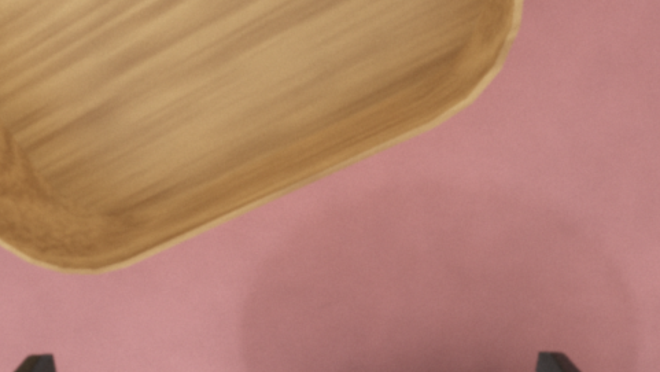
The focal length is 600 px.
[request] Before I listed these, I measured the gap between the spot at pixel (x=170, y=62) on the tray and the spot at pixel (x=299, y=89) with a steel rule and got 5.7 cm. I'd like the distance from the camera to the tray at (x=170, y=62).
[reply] 25.2 cm
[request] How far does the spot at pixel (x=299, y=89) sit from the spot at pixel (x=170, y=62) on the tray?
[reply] 5.7 cm
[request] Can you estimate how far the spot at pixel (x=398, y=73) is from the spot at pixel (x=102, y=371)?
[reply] 23.4 cm
